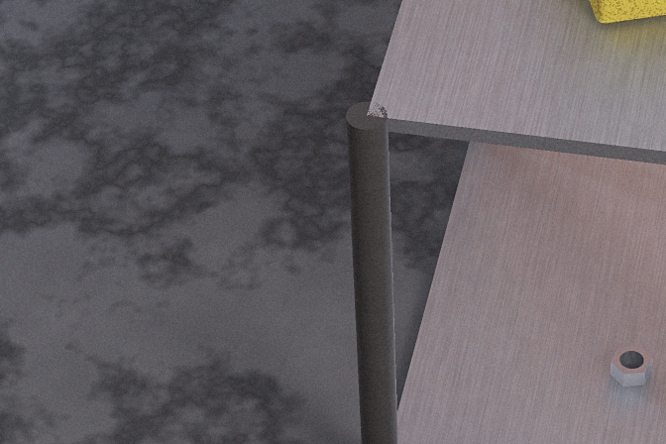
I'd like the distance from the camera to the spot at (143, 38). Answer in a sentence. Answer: The distance from the camera to the spot at (143, 38) is 138 centimetres.
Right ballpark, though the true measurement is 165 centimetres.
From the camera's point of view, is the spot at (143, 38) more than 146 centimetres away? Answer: yes
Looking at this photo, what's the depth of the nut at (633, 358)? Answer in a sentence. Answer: The distance from the camera to the nut at (633, 358) is 143 centimetres.
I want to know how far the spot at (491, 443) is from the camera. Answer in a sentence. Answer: The spot at (491, 443) is at a depth of 140 centimetres.
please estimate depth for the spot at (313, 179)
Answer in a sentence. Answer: In camera coordinates, the spot at (313, 179) has a depth of 156 centimetres.
